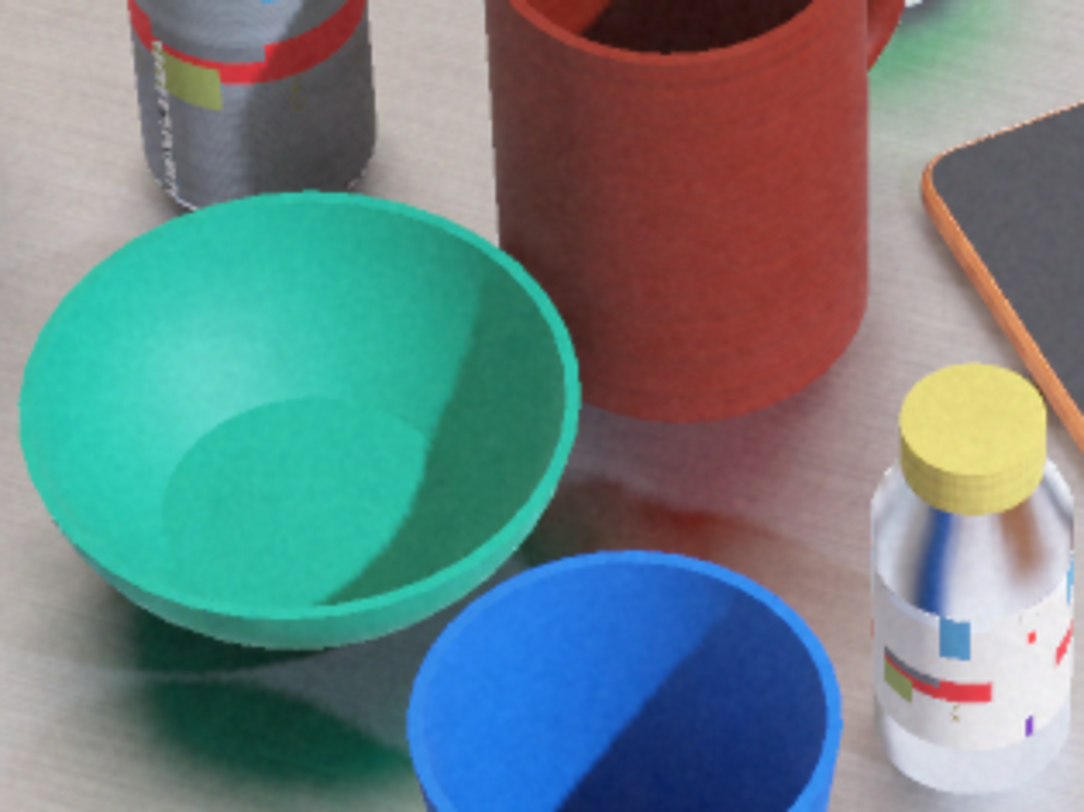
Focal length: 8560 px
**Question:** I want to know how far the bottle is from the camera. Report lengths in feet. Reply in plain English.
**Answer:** Looks like 5.8 ft.

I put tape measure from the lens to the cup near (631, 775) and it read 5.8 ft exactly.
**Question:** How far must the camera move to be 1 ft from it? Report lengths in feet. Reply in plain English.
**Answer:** It works out to 4.8 ft.

